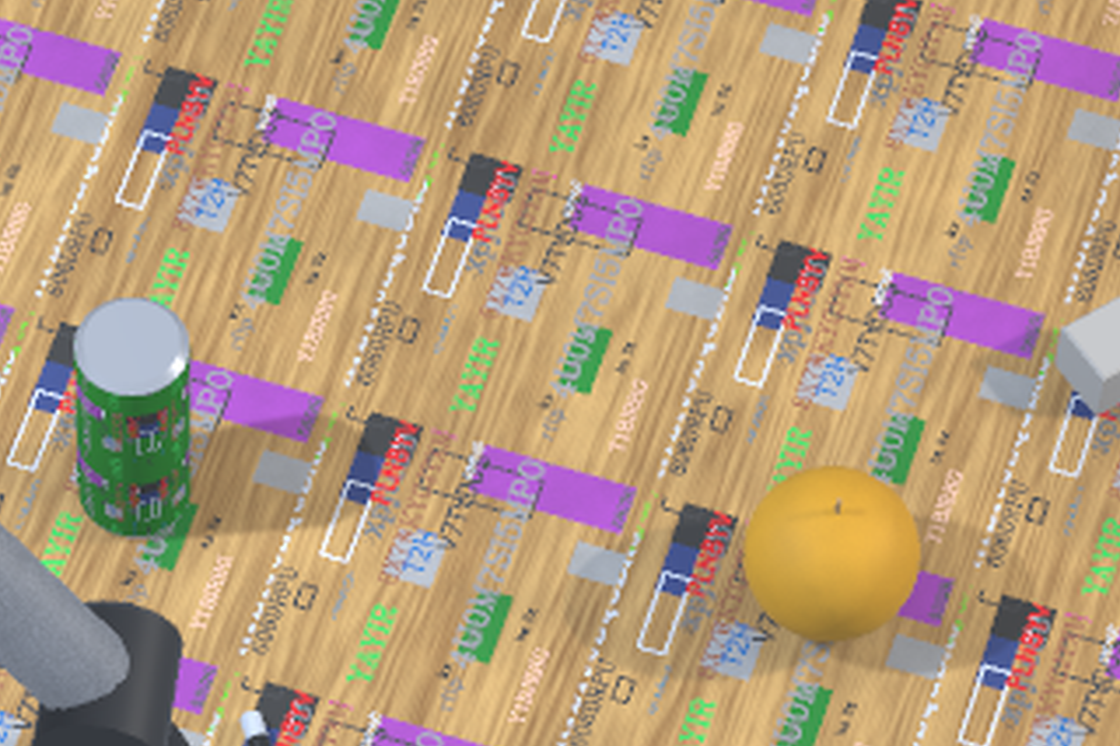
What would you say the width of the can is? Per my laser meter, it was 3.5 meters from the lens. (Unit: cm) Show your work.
Distance from the camera: about 350.0 cm, as given
Endpoints: (79, 418), (187, 415)
Size in the image = sqrt((187 - 79)^2 + (418 - 415)^2) = 108 px
Focal length: about 7520 px
Real size = distance from the camera * size in the image / focal length = 350.0 * 108 / 7520 = 5.0 cm
